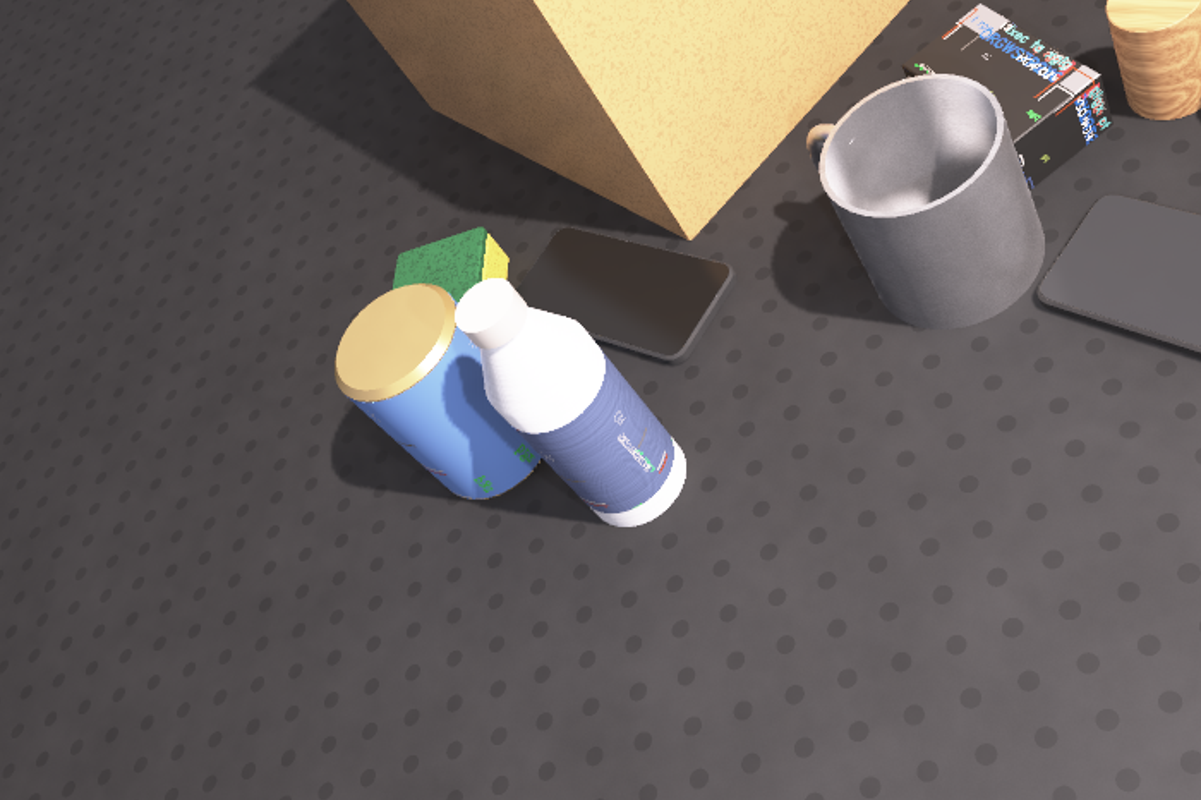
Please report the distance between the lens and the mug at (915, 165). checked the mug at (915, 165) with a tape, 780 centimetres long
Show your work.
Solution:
780 centimetres can't be right, so I'll go by the picture.
Actual span ~ 12.7 cm
Edges: (882, 88), (996, 315)
Span in pixels = sqrt((996 - 882)**2 + (315 - 88)**2) = 254 px
Focal length ~ 1330 px
Depth = focal length * actual span / span in pixels = 1330 * 12.7 / 254 = 66.5 cm
